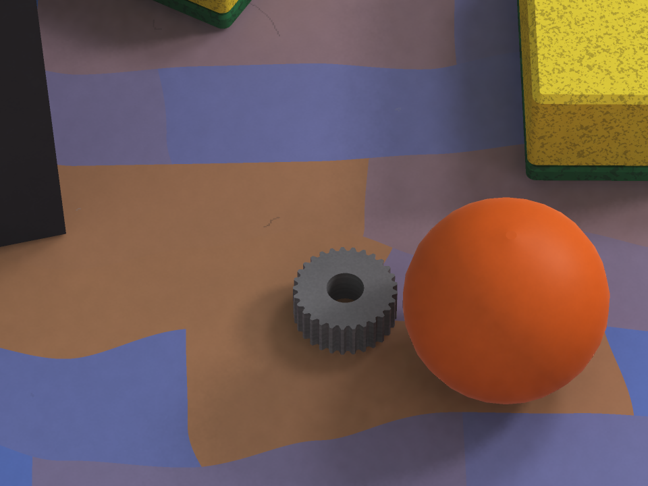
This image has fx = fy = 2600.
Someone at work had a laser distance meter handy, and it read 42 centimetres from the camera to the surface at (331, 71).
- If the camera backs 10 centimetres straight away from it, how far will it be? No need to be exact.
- Going by the figure you gave, it's 52 centimetres.
